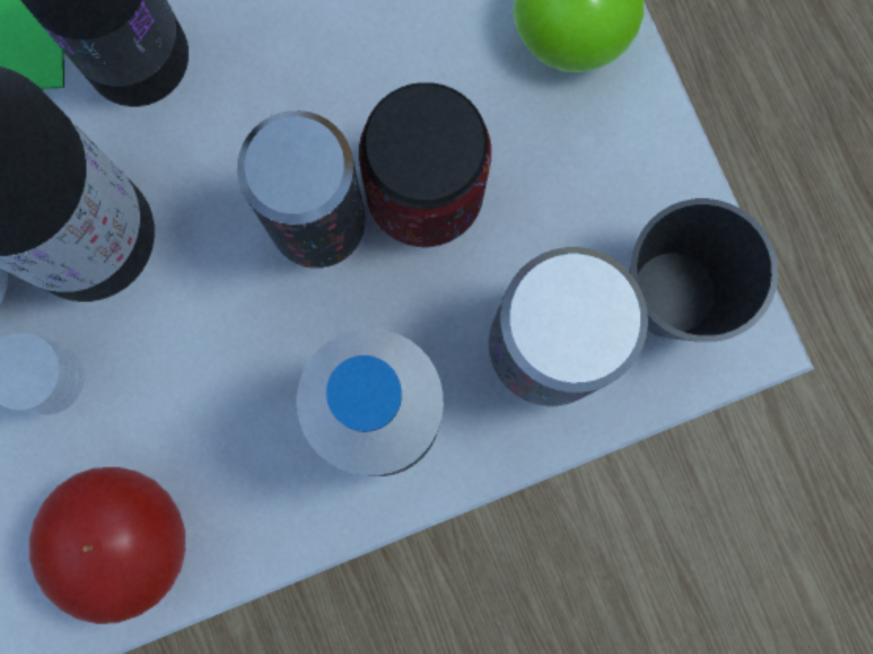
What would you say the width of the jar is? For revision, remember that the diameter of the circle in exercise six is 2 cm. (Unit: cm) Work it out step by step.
Depth ≈ 62.5 cm
Edge pixels: (360, 164), (489, 164)
Apparent size = 489 − 360 = 129 px
Focal length ≈ 1330 px
Real size = depth × apparent size / focal length = 62.5 × 129 / 1330 = 6.1 cm
